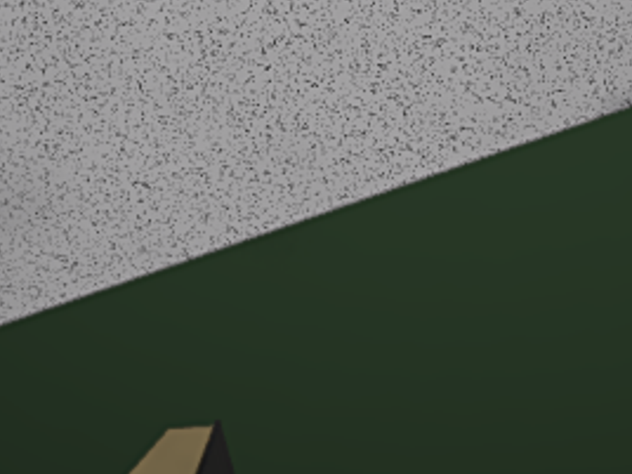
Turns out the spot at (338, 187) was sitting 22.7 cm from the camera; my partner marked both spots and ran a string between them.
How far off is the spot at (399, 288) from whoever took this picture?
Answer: 96.1 cm
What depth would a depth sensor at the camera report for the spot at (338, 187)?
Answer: 22.7 cm
